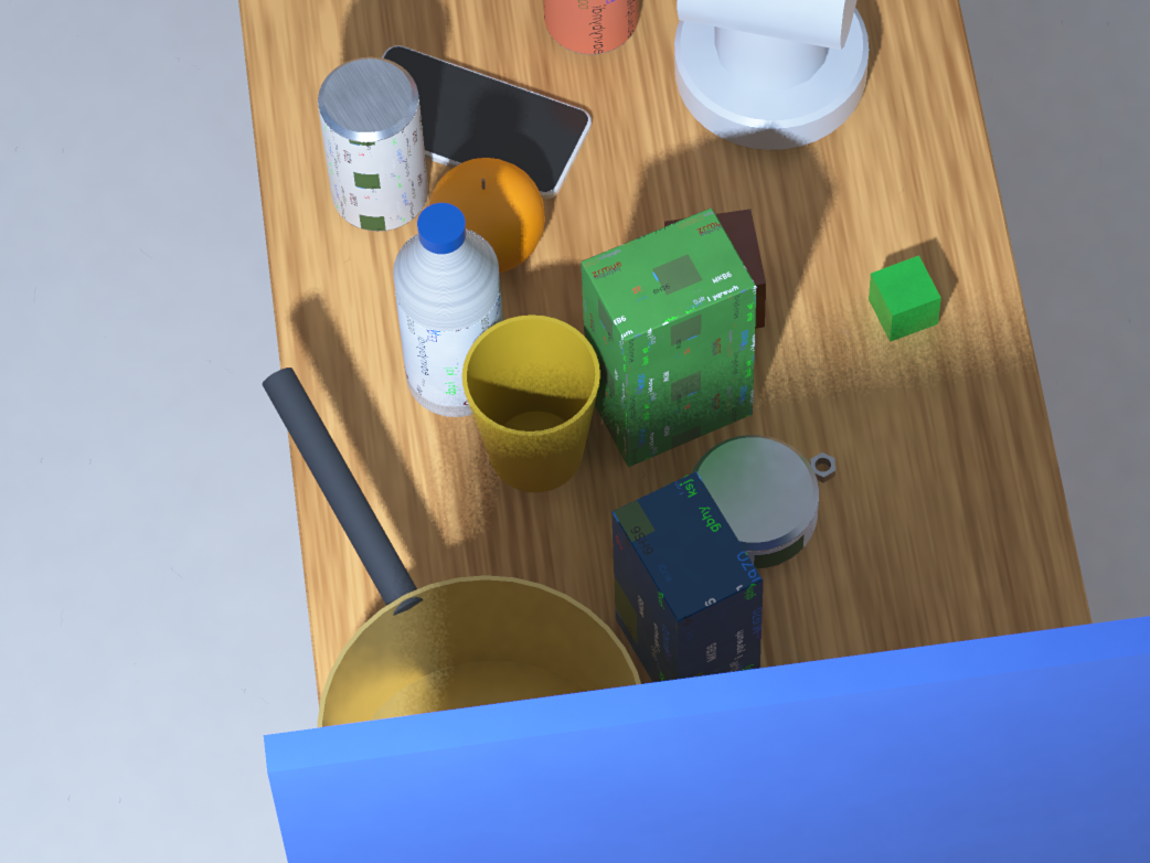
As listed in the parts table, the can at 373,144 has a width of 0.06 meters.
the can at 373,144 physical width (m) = 0.06
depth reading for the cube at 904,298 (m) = 2.52
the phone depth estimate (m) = 2.6
